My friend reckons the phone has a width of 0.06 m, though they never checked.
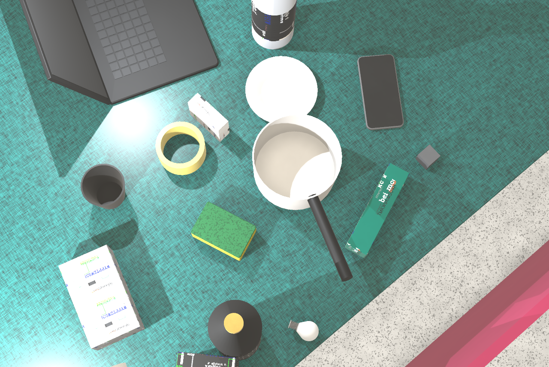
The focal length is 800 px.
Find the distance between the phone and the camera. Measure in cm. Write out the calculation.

Real span ≈ 7.7 cm
Opposite edges: (361, 94), (398, 89)
Span in the image = sqrt((398 - 361)^2 + (94 - 89)^2) = 37 px
Distance = focal length * real span / span in the image = 800 * 7.7 / 37 = 166.5 cm
